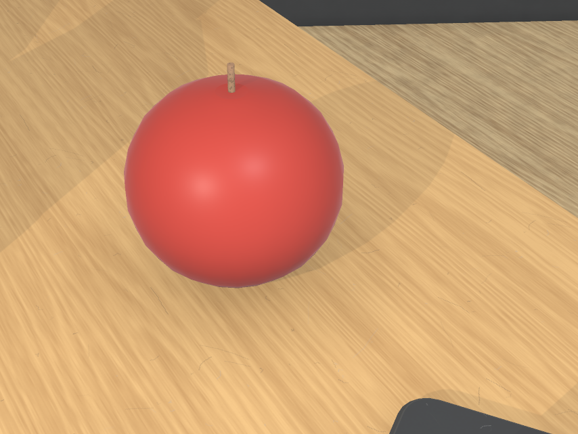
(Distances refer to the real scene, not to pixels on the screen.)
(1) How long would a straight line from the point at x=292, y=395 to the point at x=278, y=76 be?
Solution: 22.3 cm
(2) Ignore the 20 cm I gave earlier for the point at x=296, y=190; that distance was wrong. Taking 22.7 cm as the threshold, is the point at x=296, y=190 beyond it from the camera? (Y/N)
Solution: Y
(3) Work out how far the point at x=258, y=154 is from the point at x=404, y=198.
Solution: 11.1 cm
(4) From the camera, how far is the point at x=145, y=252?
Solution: 36.2 cm
